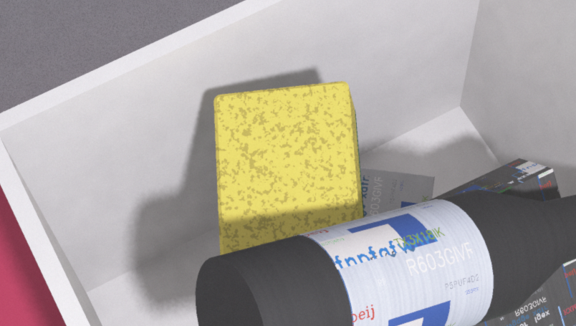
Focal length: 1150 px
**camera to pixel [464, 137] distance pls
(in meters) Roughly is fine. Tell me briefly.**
0.78 m or so.

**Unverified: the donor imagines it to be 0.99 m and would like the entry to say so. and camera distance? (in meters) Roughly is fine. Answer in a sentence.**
Pixel [464, 137] sits about 0.78 m away.

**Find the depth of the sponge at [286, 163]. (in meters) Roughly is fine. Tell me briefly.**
Depth: 0.56 m.

